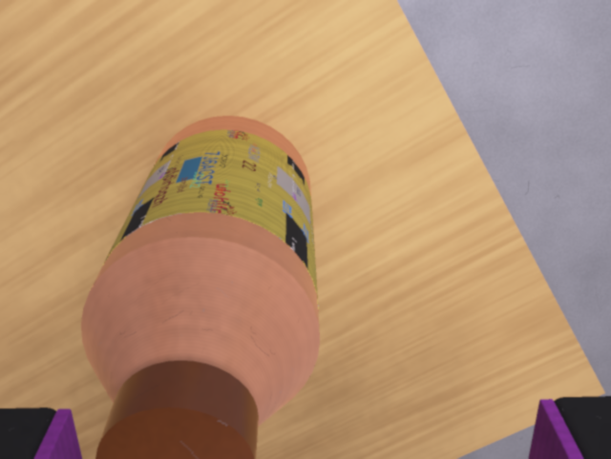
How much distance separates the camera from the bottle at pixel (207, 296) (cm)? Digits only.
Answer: 13.5
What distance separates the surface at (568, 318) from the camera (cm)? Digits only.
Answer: 26.5
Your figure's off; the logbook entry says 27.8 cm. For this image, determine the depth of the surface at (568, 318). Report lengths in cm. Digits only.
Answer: 27.8
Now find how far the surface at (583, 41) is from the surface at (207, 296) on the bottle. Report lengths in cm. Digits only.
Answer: 16.5
